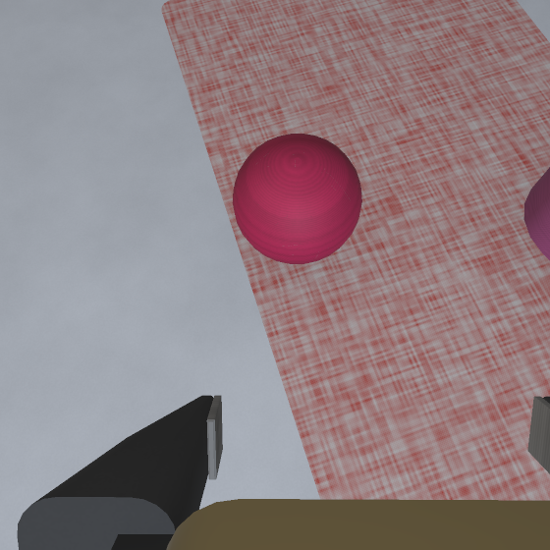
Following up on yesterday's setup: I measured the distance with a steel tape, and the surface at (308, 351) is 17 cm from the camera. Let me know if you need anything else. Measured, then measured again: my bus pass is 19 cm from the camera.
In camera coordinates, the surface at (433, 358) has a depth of 16.7 cm.
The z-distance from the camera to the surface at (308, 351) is 17 cm.
